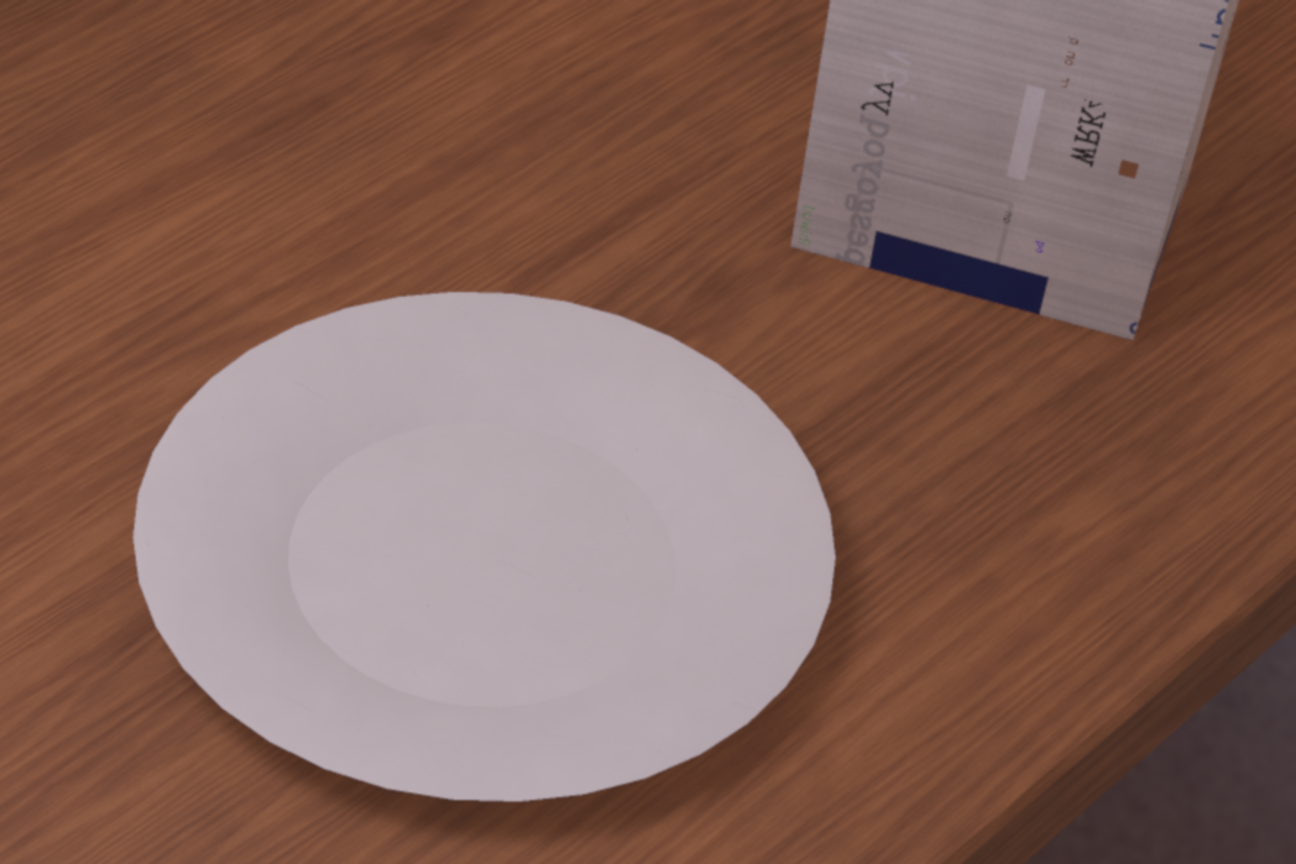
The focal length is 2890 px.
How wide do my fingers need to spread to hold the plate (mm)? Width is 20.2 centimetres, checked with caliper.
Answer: Using the given value, 202 millimeters.
